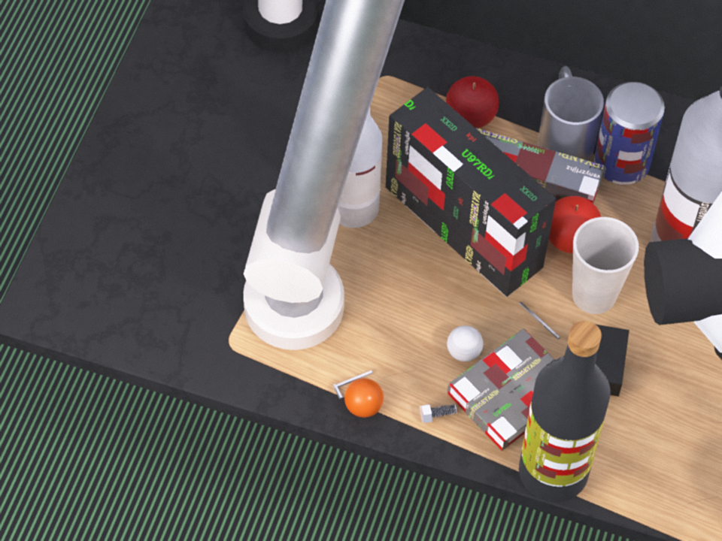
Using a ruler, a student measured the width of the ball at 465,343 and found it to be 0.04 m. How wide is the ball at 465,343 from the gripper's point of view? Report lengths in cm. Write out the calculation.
Physical size: about 4.0 cm, as given
So the width is 4.0 cm.
